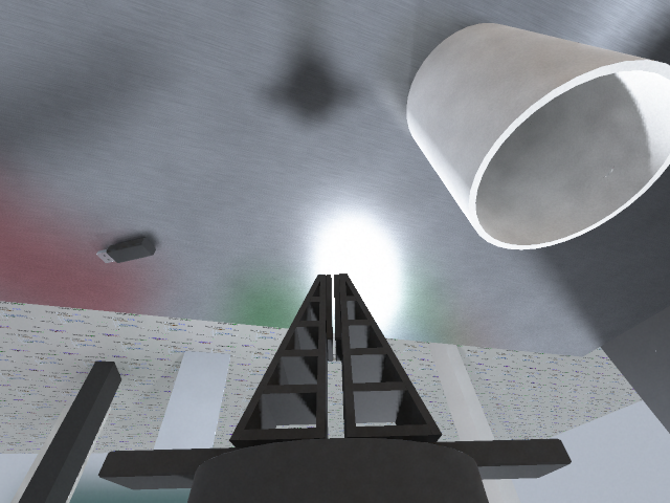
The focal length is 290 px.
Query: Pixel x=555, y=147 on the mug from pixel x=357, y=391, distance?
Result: ~7.2in
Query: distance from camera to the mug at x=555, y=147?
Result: ~6.8in
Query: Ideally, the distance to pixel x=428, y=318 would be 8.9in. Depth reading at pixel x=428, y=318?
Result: ~15.1in
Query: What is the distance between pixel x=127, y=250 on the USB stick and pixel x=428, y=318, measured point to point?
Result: ~13.5in
